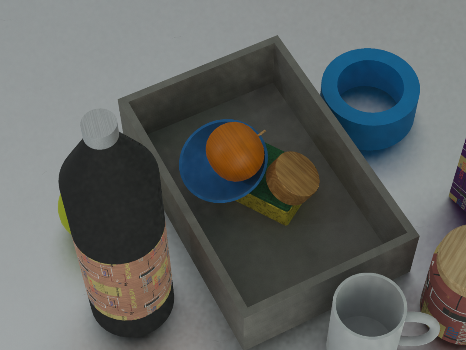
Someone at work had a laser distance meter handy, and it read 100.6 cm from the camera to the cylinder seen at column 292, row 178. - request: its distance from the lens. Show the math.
Distance ≈ 100.6 cm (as stated)
Answer: 100.6 cm
